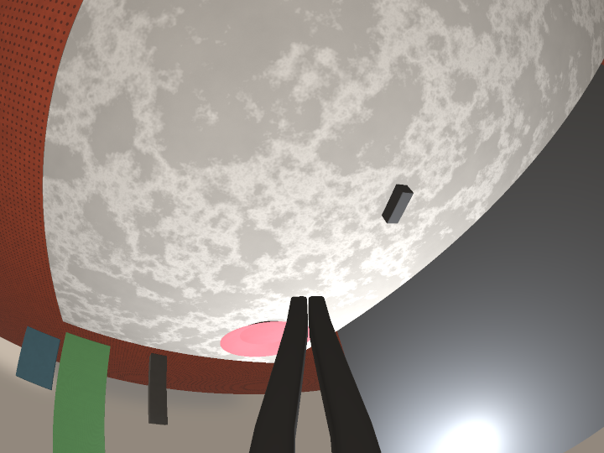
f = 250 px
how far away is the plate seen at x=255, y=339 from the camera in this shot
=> The plate seen at x=255, y=339 sits about 19.5 inches away.
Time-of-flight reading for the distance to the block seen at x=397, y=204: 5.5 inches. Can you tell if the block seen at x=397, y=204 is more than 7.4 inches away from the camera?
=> no
